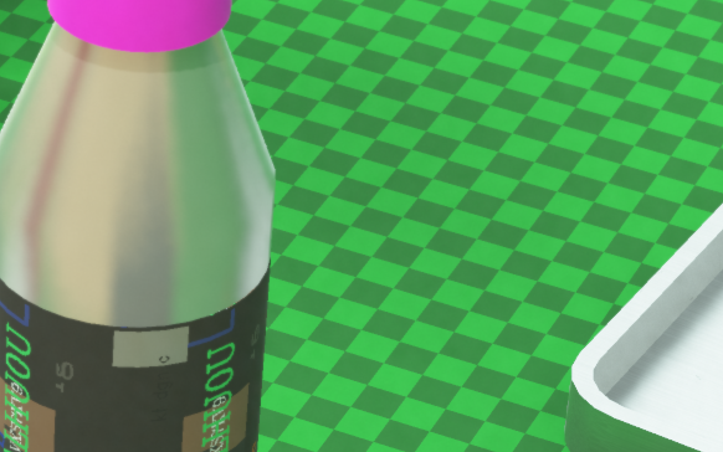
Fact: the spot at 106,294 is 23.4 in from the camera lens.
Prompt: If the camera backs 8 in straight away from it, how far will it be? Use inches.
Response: 31.4 in.

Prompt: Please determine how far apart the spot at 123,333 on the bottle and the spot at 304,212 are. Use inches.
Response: Approx. 6.7 in.

